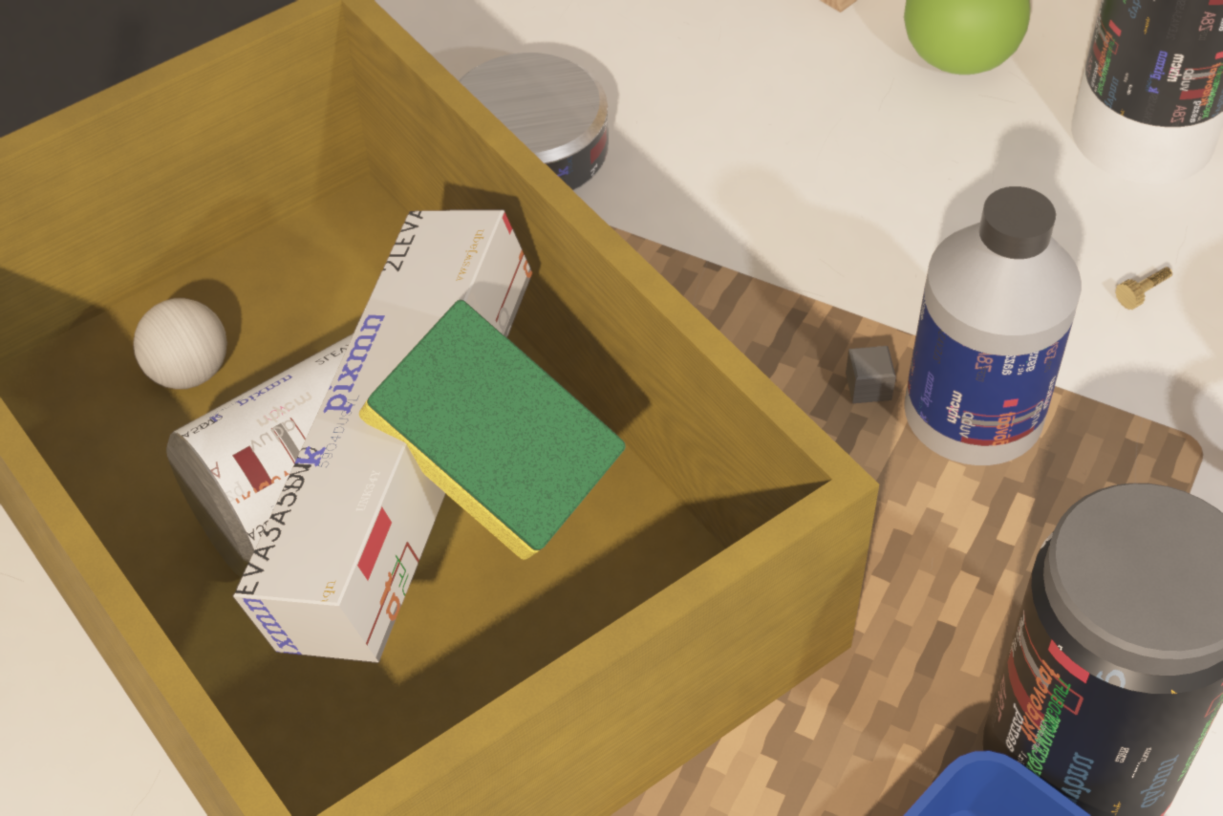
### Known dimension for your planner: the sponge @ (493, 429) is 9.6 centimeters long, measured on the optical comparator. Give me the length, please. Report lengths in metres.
The stated value is 0.096 metres.

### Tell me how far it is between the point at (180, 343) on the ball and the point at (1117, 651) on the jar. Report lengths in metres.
I get 0.491 metres.

